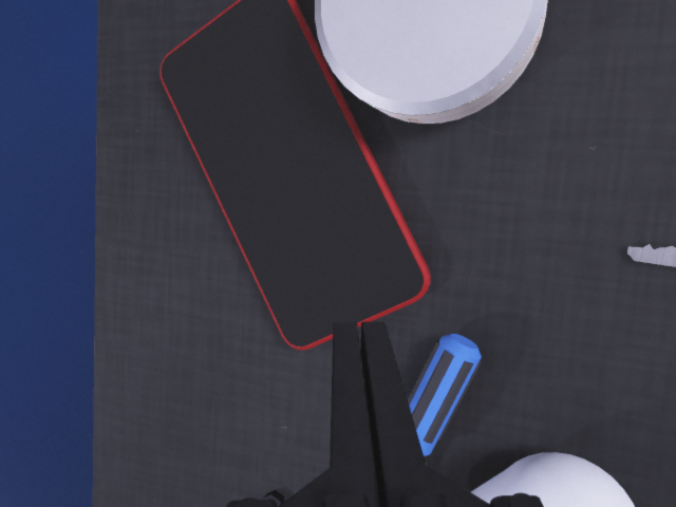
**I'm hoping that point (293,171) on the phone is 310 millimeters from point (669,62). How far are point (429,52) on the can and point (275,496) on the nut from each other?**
The distance is about 217 millimeters.

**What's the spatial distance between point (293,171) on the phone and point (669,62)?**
My estimate is 152 millimeters.

